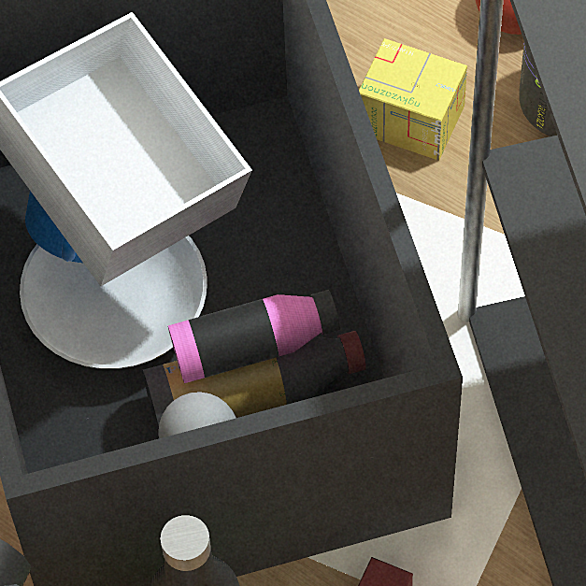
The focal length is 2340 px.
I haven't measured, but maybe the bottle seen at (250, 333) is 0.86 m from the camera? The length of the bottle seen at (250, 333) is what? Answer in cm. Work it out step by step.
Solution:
Depth ≈ 165.9 cm
Edge pixels: (176, 354), (335, 309)
Size in the image = √((335 - 176)² + (354 - 309)²) = 165 px
Actual size = depth · size in the image / focal length = 165.9 · 165 / 2340 = 11.7 cm
